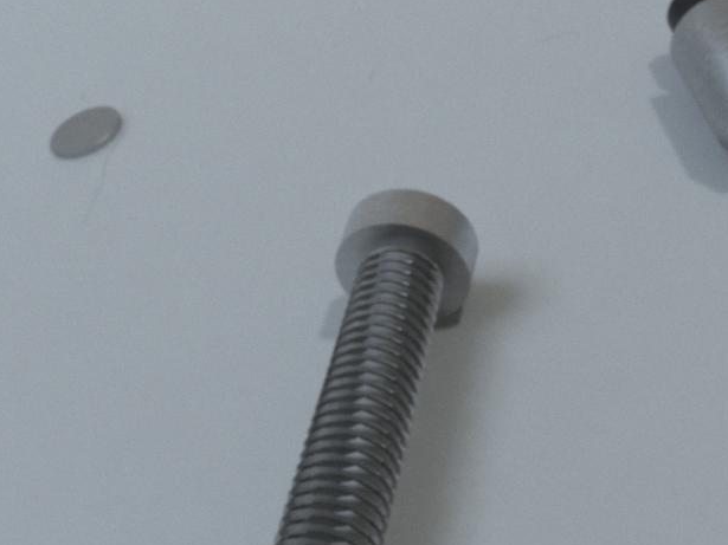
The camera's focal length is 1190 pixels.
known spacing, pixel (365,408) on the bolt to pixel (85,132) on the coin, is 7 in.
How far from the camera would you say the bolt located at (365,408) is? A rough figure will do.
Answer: 8 in.
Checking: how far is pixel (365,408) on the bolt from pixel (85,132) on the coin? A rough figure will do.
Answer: 7 in.
